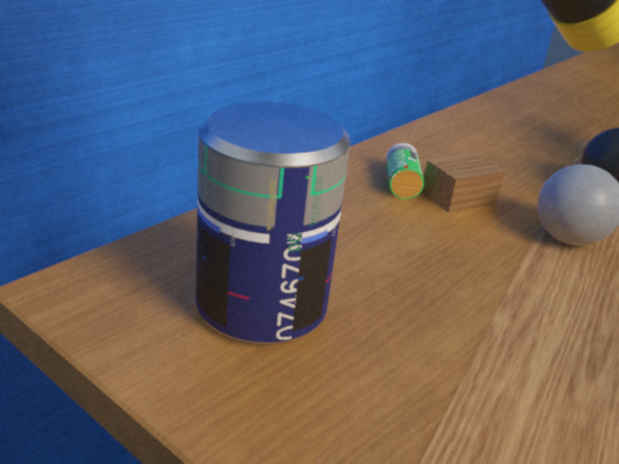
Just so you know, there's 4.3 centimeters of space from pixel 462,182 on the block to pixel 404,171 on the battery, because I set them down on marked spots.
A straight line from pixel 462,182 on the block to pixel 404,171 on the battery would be 4.3 centimeters long.
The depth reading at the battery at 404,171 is 49.9 centimeters.
